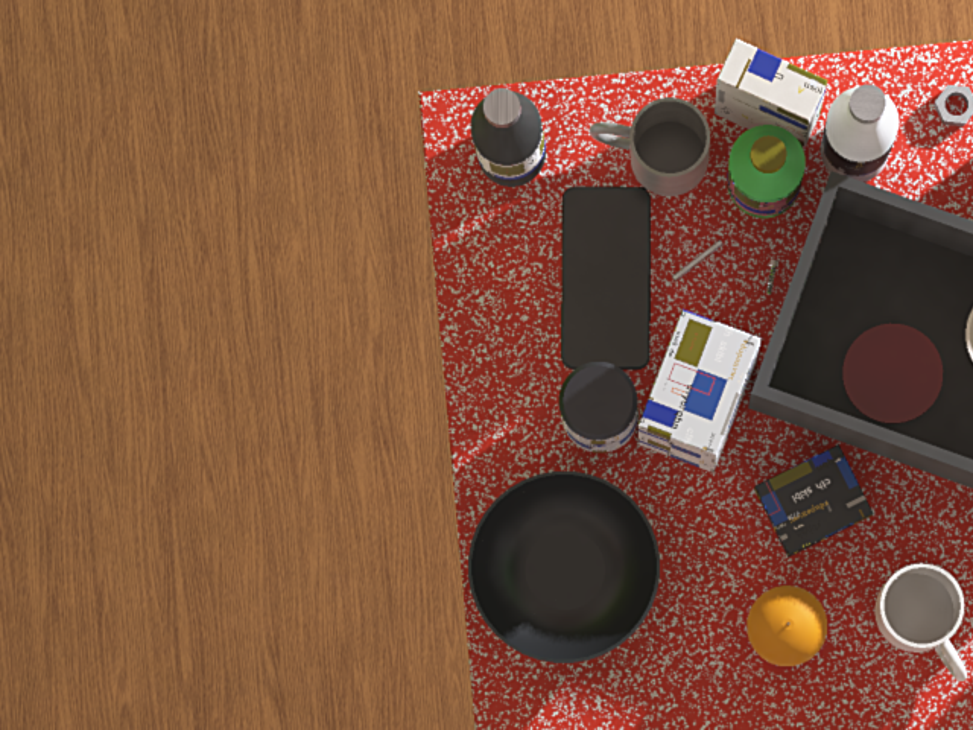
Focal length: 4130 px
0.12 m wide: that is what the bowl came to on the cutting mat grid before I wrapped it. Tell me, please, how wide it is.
The span of the bowl from edge to edge is 0.12 m.
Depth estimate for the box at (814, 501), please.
The camera depth at the box at (814, 501) is 2.62 m.
